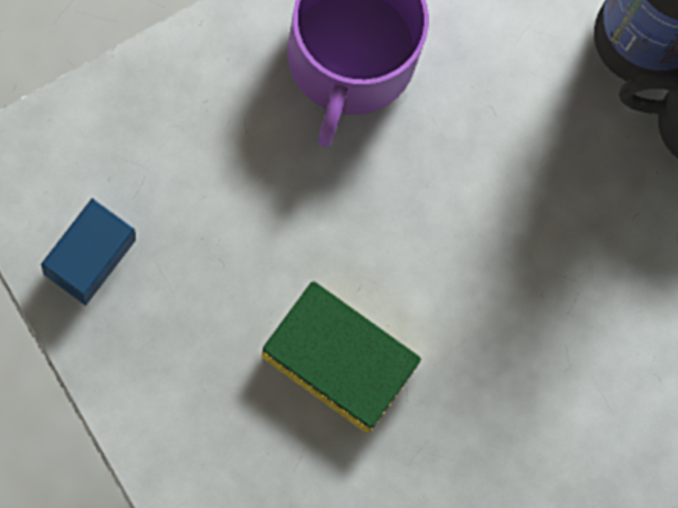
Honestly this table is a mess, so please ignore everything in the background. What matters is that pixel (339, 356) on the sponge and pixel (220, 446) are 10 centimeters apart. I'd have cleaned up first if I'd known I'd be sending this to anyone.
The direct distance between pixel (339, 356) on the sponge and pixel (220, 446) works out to 10 centimeters.
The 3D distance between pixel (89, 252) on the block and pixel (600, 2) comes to 40 centimeters.
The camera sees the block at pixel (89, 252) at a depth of 157 centimeters.
